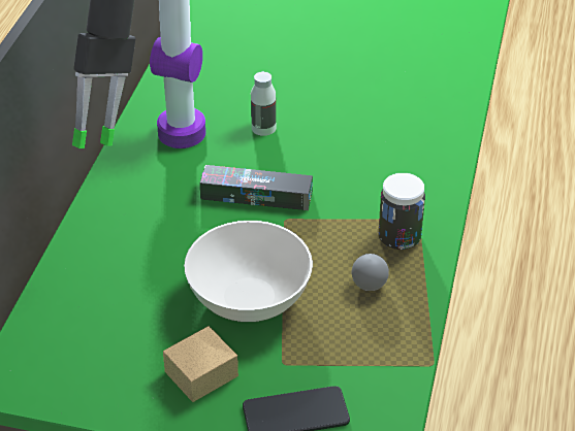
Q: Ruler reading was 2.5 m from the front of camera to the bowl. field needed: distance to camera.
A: 2.5 m.
